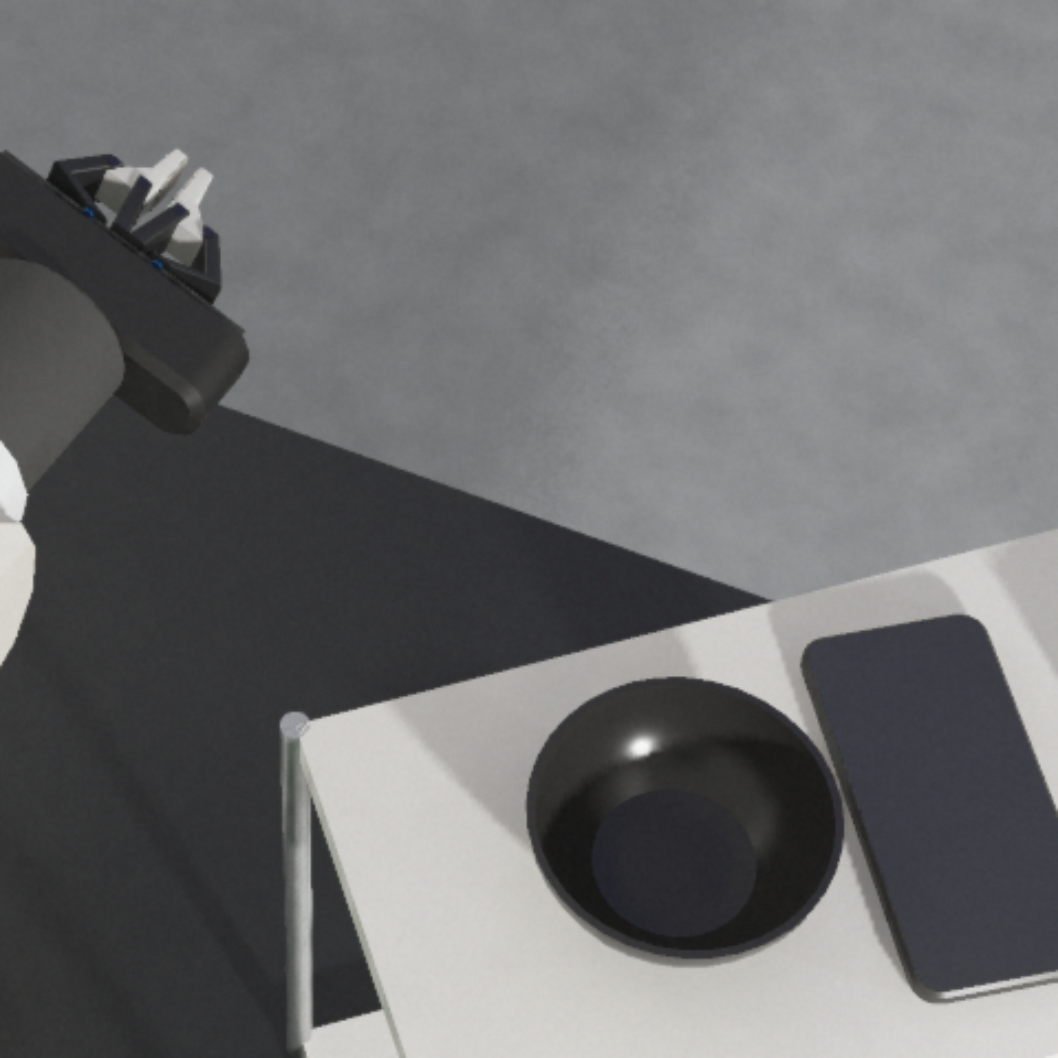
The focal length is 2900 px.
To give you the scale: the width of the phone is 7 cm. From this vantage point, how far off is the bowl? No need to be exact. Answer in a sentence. The depth is 100 cm.
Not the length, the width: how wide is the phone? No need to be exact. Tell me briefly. 7 cm wide.
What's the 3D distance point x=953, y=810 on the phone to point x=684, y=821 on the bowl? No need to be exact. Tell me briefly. 9 cm
